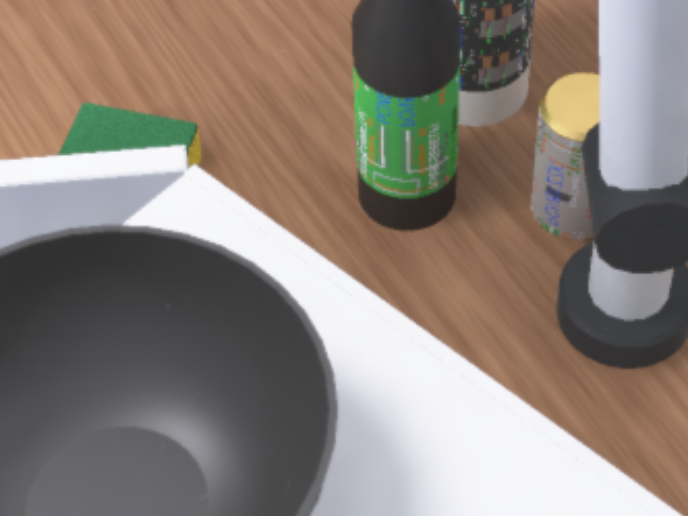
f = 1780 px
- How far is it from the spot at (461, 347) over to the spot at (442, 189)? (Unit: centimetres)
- Estimated: 12.4 cm.
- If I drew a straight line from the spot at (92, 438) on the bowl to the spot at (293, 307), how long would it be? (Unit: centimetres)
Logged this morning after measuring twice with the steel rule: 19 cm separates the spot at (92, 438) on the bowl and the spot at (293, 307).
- According to the information above, 19 cm.
